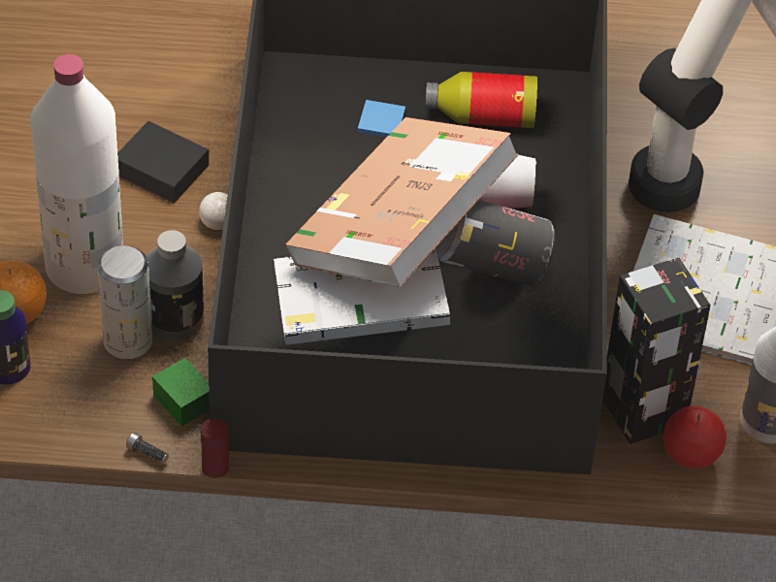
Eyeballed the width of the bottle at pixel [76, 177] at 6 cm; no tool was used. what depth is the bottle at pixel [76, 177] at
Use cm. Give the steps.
Real size ≈ 8.6 cm
Endpoints: (36, 177), (117, 170)
Size in the image = sqrt((117 - 36)^2 + (177 - 170)^2) = 81 px
Focal length ≈ 2600 px
Depth = focal length * real size / size in the image = 2600 * 8.6 / 81 = 276.0 cm
